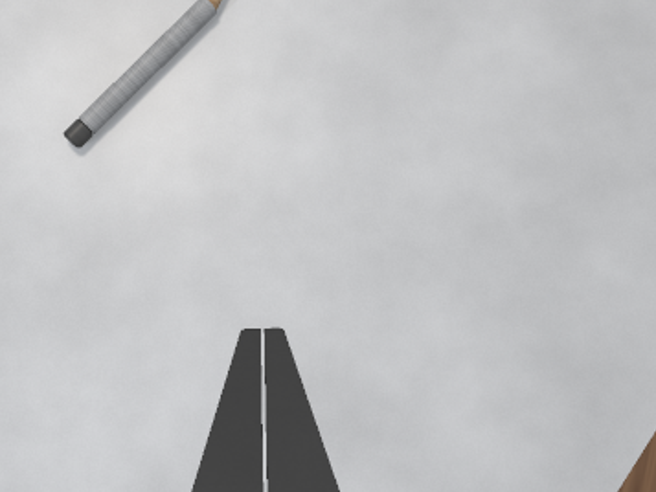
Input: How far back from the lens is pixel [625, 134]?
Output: Estimated at 11.8 inches.
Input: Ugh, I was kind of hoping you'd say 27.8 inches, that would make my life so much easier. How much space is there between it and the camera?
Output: Depth: 11.8 inches.
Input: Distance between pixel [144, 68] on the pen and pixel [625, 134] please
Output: approx 7.9 inches
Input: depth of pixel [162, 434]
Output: Somewhere near 10.3 inches.
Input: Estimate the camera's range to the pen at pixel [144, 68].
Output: I'd say 10.7 inches.
